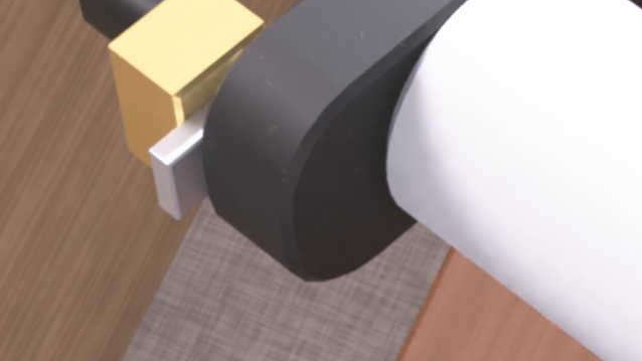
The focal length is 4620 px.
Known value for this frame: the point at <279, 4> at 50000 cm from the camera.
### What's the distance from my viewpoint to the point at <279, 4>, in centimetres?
It looks closer to 204.9 cm, so I'd double-check that 50000 cm.

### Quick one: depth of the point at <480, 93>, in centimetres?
84.8 cm

